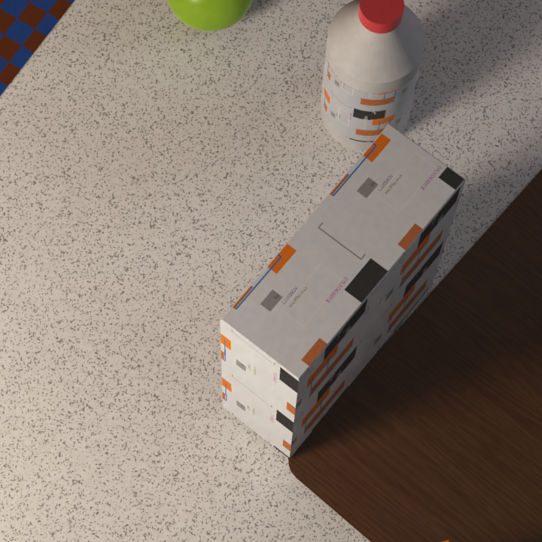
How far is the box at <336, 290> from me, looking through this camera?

1023 millimeters.

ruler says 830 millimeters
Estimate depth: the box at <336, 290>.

830 millimeters.

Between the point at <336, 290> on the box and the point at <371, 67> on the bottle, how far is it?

166 millimeters.

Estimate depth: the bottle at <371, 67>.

940 millimeters.

